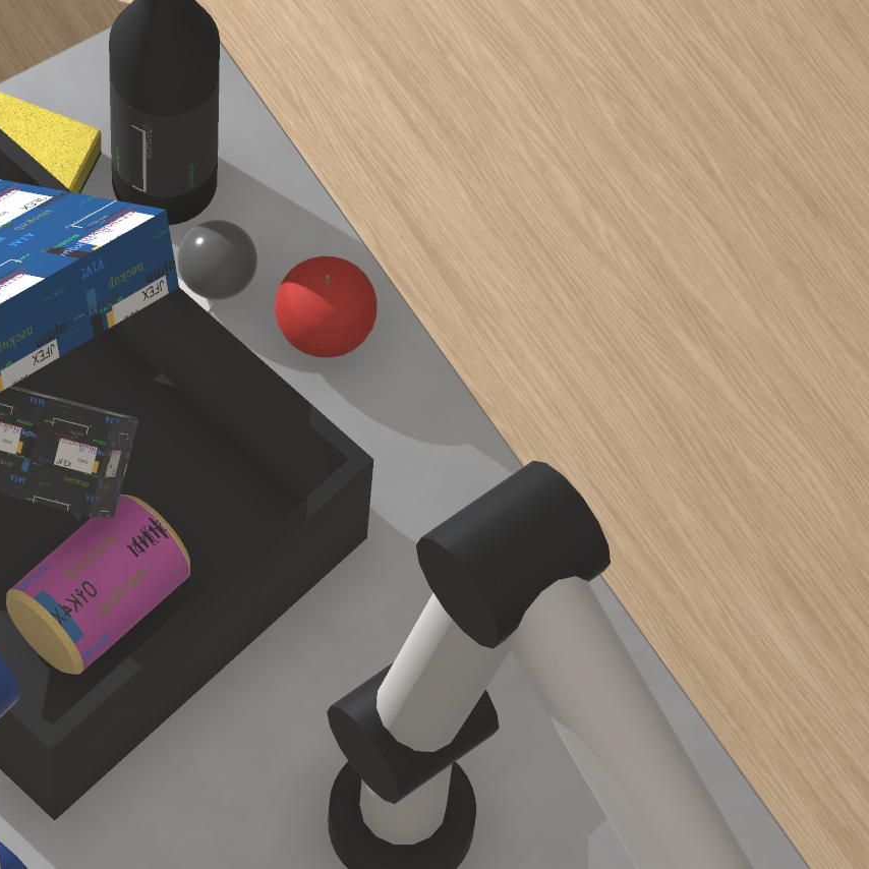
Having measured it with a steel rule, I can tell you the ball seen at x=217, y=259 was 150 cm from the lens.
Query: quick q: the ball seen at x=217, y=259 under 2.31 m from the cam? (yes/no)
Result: yes
